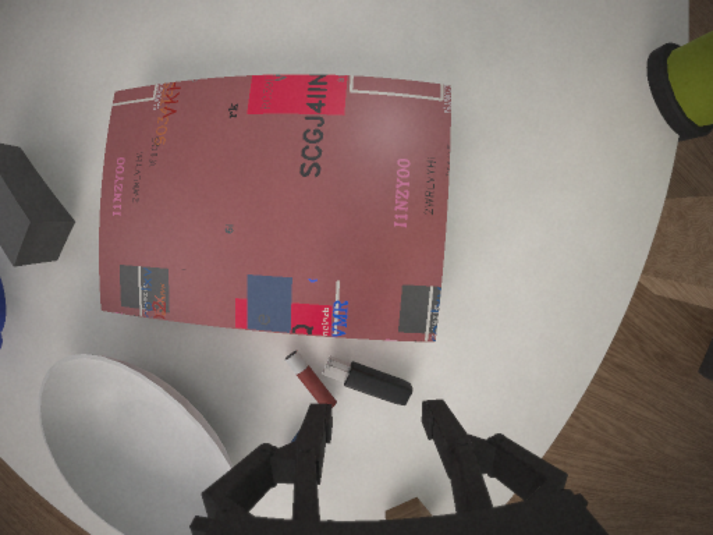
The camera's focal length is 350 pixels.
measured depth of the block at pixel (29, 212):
0.169 m.
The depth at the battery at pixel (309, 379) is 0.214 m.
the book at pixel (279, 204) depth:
0.186 m.
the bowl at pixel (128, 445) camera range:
0.228 m.
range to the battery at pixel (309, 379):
0.214 m.
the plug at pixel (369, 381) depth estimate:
0.21 m.
